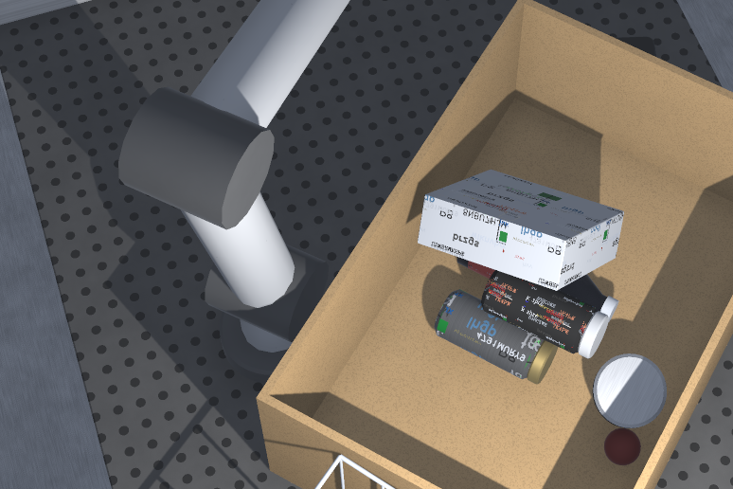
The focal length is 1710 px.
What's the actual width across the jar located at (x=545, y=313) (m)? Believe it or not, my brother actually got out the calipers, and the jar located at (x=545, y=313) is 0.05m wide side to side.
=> Based on your figure, 0.05m.
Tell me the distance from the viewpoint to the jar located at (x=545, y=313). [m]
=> 1.77m from the camera.
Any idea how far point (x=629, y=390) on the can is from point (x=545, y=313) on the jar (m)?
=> It comes to 0.12m.
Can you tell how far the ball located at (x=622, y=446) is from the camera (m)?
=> That's 1.76m.
